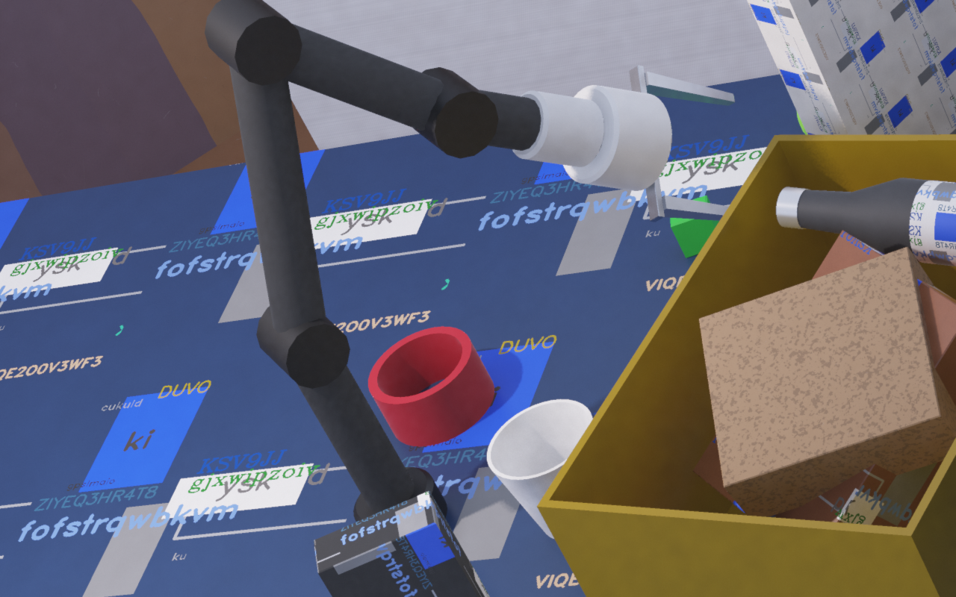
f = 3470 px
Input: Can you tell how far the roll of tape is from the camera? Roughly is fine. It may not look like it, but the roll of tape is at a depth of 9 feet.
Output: 9 feet.
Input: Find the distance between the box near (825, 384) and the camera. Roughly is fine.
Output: 8 feet.
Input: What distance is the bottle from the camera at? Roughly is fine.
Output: 8 feet.
